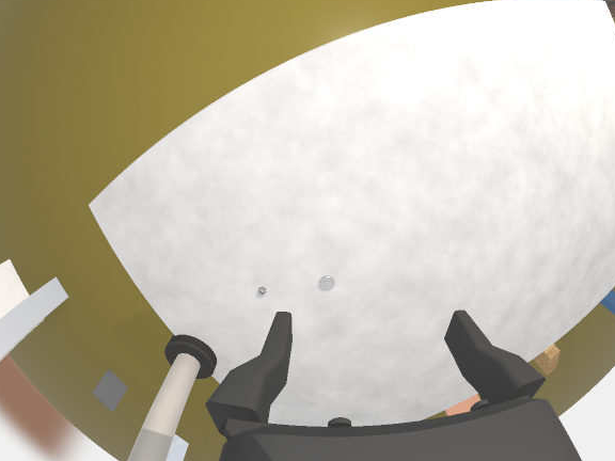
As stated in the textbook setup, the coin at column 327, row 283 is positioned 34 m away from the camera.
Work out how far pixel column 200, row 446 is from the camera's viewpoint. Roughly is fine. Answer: Approximately 174 cm
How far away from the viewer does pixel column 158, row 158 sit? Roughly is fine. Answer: Approximately 29 cm
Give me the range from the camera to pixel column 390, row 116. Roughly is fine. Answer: Approximately 27 cm
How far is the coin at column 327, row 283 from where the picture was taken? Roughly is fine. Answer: About 34 cm, going by the photo. Is 34 m a typo?
